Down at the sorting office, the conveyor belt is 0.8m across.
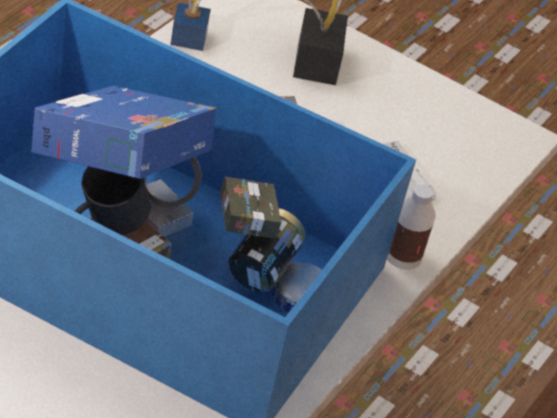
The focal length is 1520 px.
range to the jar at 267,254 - 2.17m.
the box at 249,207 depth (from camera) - 2.16m.
